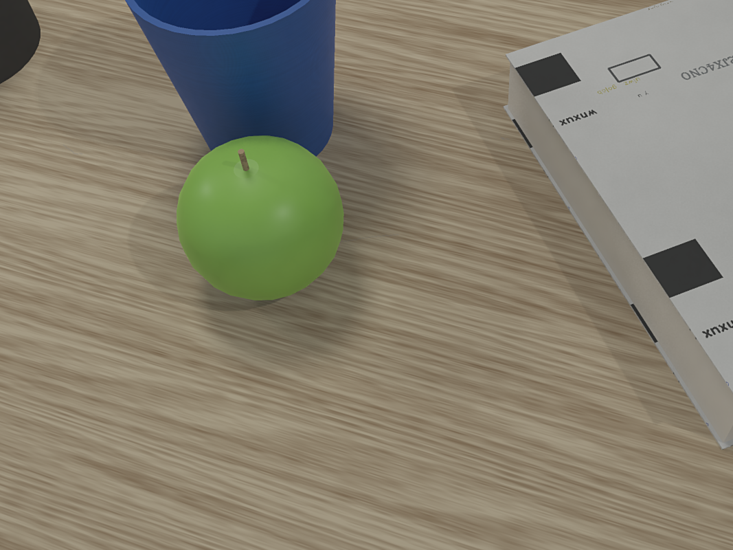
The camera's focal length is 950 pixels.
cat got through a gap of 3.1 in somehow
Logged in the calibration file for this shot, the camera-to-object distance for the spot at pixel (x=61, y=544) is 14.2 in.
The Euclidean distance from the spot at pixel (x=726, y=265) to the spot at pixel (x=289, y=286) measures 6.7 in.
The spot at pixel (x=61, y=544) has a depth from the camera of 14.2 in.
